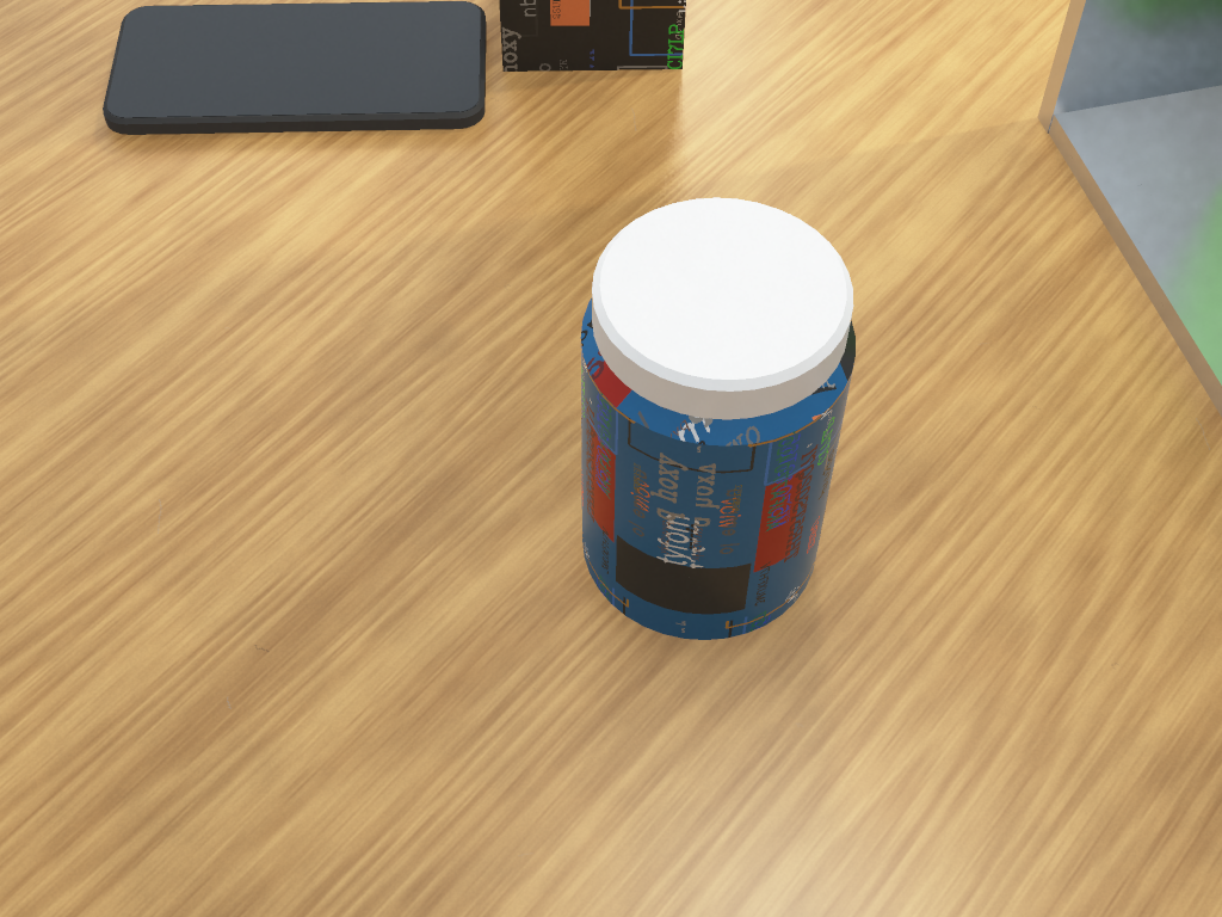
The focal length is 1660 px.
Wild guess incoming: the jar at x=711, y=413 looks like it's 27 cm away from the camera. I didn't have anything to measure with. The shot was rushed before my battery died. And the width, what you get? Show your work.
Distance from the camera ≈ 43.8 cm
Opposite edges: (581, 419), (843, 419)
Span in the image = 843 - 581 = 262 px
True span = distance from the camera × span in the image / focal length = 43.8 × 262 / 1660 = 6.9 cm
